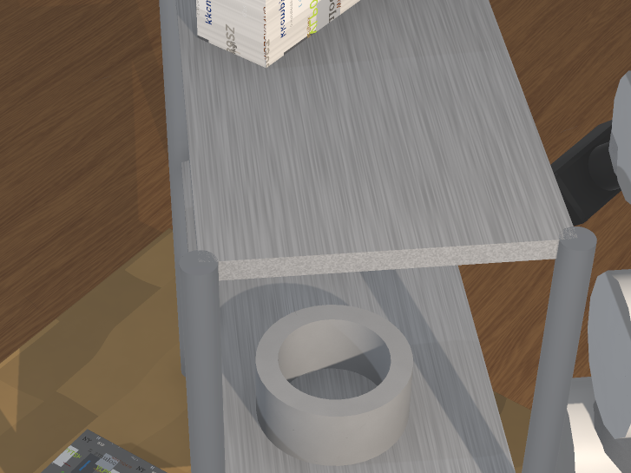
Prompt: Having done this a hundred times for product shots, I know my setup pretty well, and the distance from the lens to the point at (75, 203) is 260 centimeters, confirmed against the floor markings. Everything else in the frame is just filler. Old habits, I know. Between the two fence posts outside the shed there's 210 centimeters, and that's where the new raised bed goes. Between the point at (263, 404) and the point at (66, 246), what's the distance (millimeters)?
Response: 1556 mm.

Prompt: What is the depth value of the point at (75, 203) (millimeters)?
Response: 2600 mm.

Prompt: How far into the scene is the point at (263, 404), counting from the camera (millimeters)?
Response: 1008 mm.

